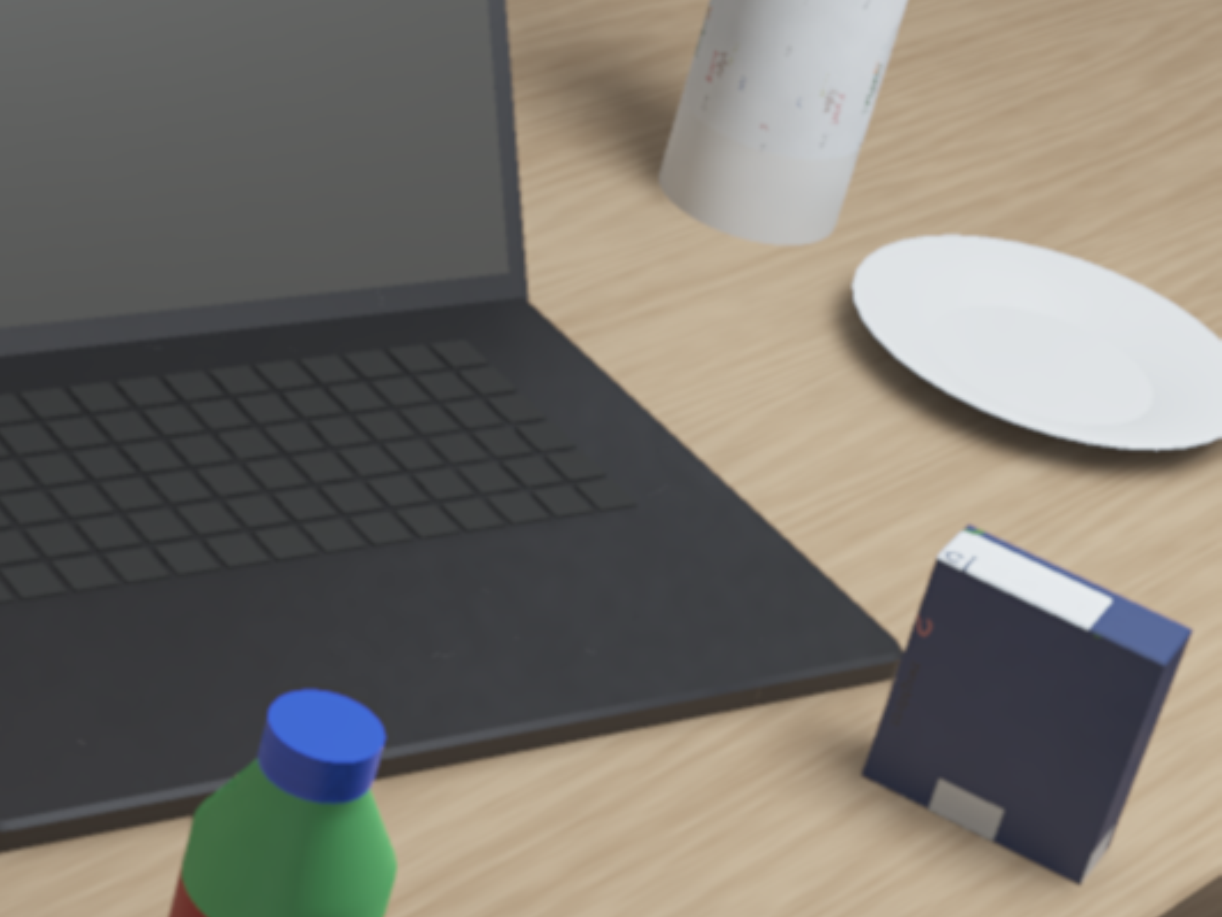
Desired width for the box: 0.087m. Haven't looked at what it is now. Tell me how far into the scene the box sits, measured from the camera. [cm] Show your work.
Physical span: about 8.0 cm
Edge pixels: (906, 649), (1141, 759)
Span in pixels = sqrt((1141 - 906)^2 + (759 - 649)^2) = 259 px
Focal length: about 3840 px
Distance = focal length * physical span / span in pixels = 3840 * 8.0 / 259 = 118.6 cm
